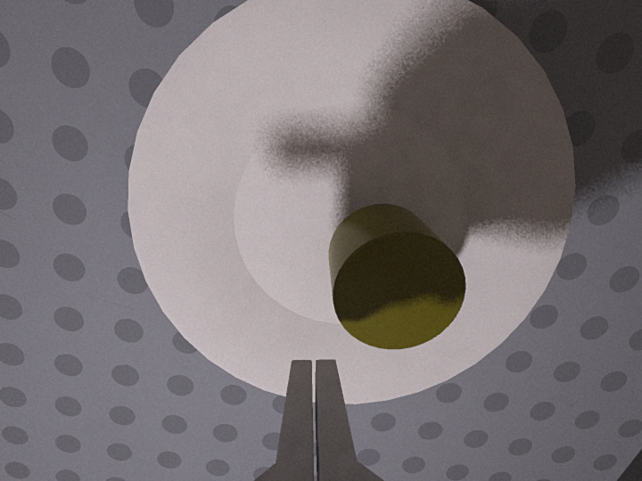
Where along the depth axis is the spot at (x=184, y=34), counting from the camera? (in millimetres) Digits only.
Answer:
141
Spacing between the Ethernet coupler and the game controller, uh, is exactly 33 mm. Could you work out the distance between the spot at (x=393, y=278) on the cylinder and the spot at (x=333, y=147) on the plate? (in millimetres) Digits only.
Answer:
65
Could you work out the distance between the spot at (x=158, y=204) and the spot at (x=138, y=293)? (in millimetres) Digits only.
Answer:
60
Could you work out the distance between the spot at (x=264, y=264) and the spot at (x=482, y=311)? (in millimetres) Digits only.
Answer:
113
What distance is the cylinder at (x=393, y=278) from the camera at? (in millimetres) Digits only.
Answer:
129
